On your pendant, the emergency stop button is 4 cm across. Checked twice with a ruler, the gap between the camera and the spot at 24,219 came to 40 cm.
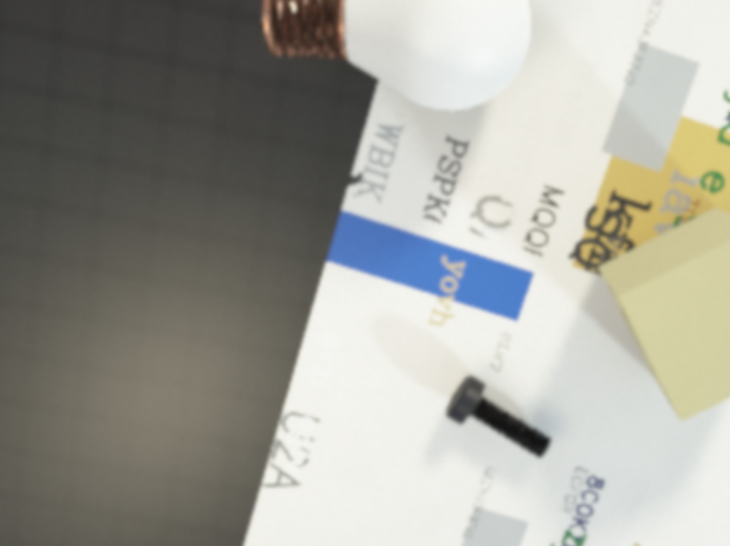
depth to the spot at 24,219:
40 cm
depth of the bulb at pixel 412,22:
30 cm
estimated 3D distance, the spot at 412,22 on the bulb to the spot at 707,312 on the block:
15 cm
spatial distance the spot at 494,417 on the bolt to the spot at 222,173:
16 cm
